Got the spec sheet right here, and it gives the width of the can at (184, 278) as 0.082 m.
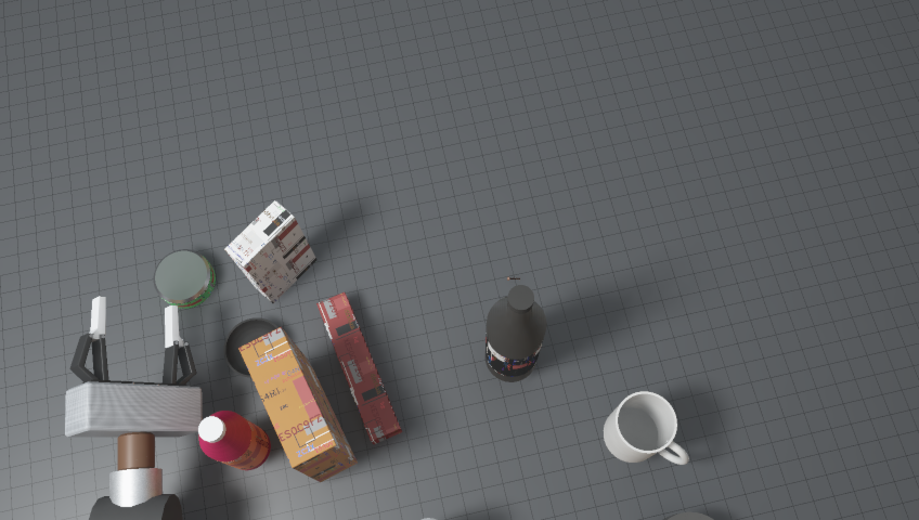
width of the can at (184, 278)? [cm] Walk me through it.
True span ≈ 8.2 cm (as stated)
There's nothing to calculate: the width is 8.2 cm.
